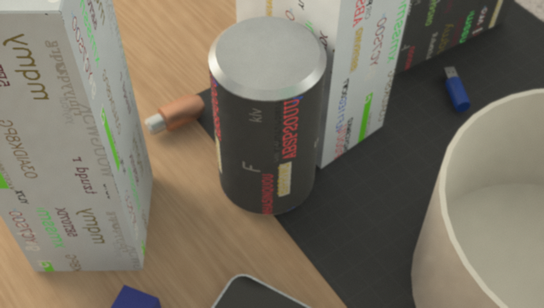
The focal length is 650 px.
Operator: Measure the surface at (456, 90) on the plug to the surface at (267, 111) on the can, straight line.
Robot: 0.204 m
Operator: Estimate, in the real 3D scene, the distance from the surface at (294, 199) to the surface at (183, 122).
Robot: 0.106 m
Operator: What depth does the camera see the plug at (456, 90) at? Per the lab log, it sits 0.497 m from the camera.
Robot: 0.497 m
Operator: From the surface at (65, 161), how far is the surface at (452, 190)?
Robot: 0.244 m
